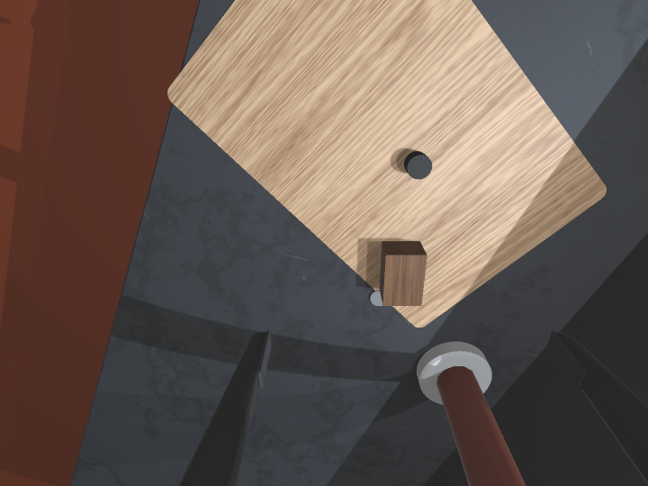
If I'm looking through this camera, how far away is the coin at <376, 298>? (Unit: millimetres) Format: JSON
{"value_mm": 446}
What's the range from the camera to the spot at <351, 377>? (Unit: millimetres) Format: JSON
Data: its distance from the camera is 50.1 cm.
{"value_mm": 501}
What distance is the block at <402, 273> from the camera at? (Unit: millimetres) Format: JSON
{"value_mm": 393}
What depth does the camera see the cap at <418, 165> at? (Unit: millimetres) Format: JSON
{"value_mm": 363}
